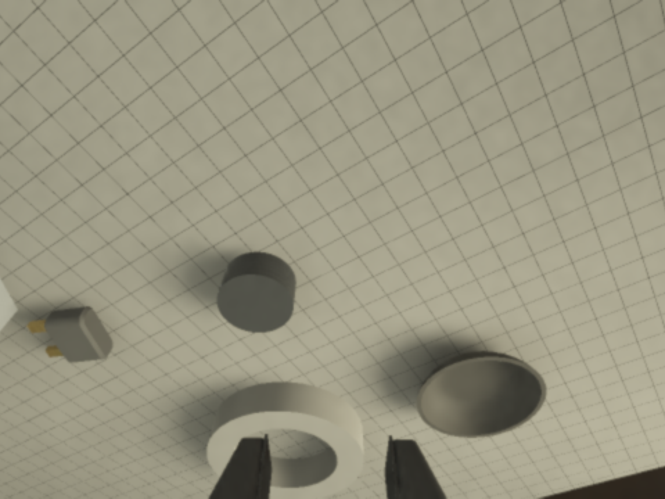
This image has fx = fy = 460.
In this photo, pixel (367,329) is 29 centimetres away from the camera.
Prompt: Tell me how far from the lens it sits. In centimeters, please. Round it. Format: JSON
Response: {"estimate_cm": 29}

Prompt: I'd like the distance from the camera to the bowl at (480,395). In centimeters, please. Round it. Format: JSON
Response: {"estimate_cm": 32}

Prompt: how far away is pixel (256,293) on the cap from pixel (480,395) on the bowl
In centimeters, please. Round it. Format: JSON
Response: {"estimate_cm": 18}

